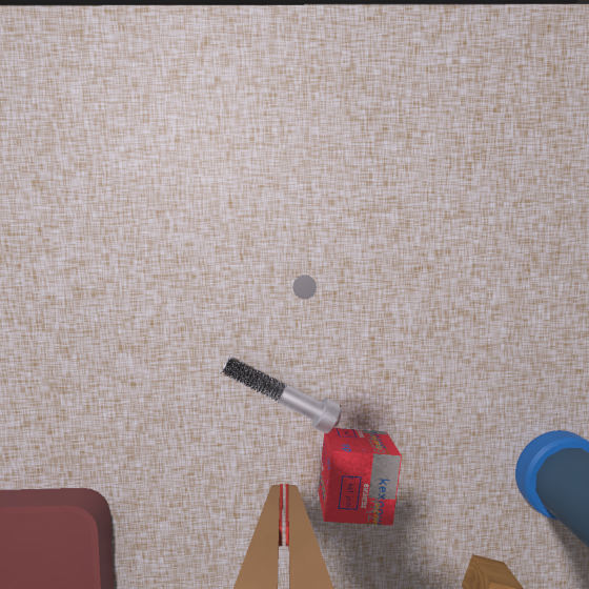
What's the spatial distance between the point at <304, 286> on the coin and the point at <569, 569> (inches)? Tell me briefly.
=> Around 17 inches, point to point.
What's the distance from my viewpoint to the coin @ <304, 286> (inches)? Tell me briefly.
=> I'd say 16 inches.
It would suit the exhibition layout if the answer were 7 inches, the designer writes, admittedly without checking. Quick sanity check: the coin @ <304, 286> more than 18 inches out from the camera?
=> No
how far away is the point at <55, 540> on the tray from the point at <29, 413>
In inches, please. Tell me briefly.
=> Roughly 5 inches.
